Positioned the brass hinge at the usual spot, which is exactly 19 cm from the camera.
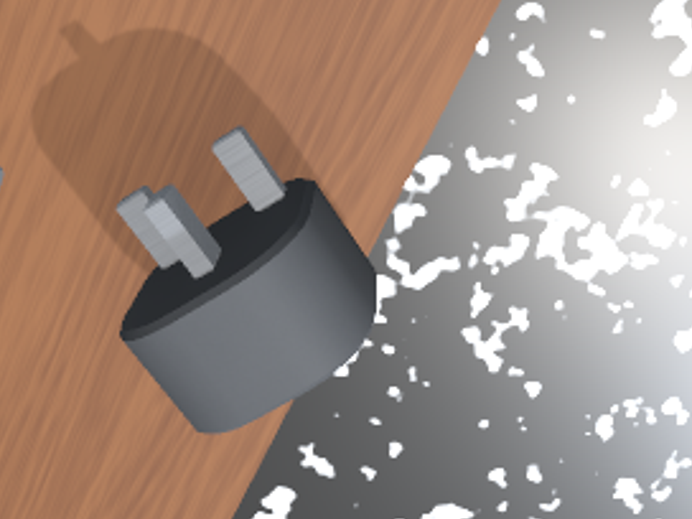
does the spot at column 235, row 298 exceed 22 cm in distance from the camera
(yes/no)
No.
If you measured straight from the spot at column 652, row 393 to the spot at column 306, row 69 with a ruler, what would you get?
The segment joining the spot at column 652, row 393 and the spot at column 306, row 69 has a length of 10 cm.
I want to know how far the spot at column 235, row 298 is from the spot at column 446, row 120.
The 3D distance between the spot at column 235, row 298 and the spot at column 446, row 120 comes to 6 cm.
